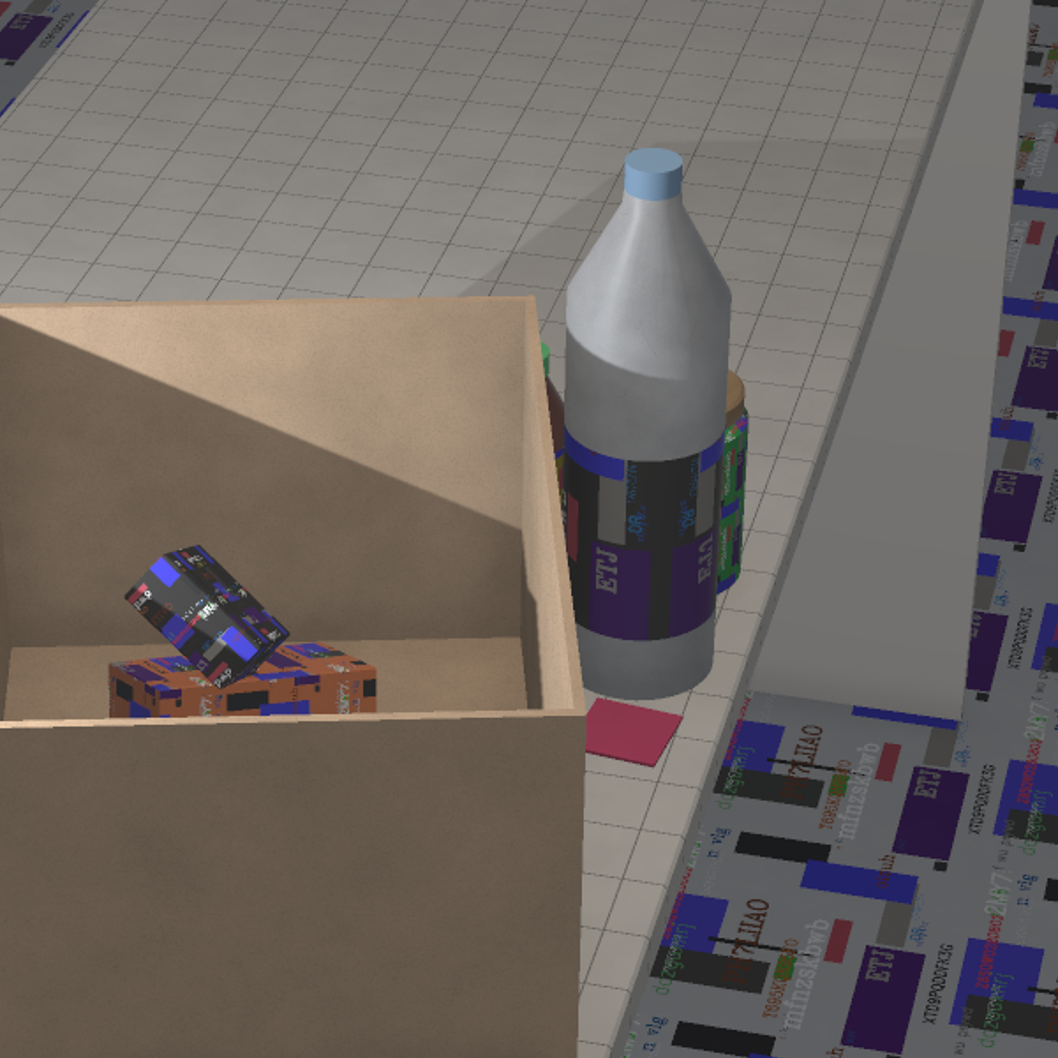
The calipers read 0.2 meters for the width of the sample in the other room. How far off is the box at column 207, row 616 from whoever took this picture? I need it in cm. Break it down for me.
Physical size ≈ 7.1 cm
Endpoints: (155, 564), (259, 665)
Size in the image = √((259 − 155)² + (665 − 564)²) = 145 px
Focal length ≈ 3660 px
Distance from the camera = focal length × physical size ÷ size in the image = 3660 × 7.1 ÷ 145 = 179.2 cm
